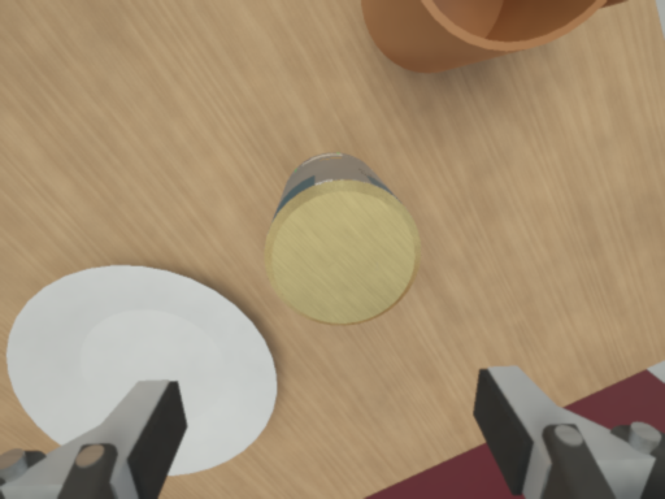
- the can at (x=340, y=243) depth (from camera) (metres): 0.167
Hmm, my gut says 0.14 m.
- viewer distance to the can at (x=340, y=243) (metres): 0.167
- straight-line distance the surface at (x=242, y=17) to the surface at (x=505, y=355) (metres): 0.333
